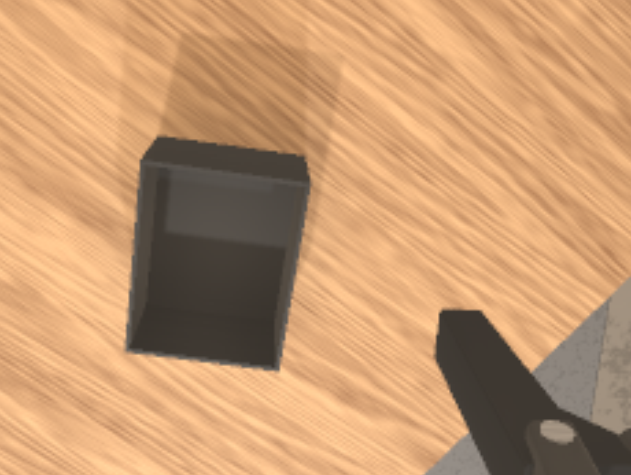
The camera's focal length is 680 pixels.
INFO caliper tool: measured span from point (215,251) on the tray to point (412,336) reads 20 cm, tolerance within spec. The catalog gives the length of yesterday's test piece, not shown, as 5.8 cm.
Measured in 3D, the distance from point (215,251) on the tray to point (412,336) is 20 cm.
